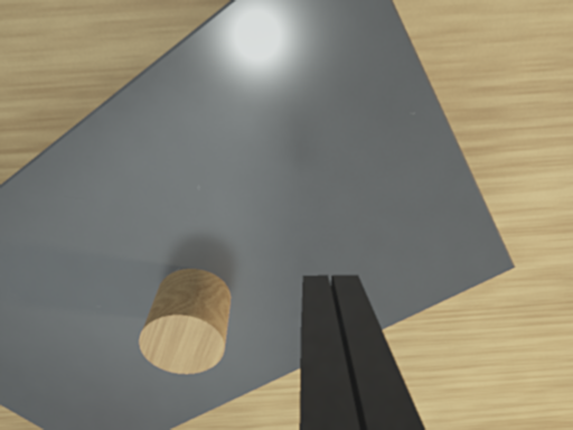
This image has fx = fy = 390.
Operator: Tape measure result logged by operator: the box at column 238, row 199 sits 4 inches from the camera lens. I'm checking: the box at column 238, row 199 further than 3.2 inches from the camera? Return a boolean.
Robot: True
